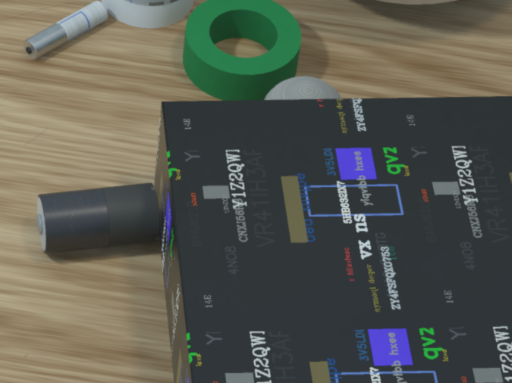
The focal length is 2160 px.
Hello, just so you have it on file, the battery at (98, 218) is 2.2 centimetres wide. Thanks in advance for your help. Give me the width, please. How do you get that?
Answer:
Real span = 2.2 cm, as given
No estimate is needed, so the answer is 2.2 cm.
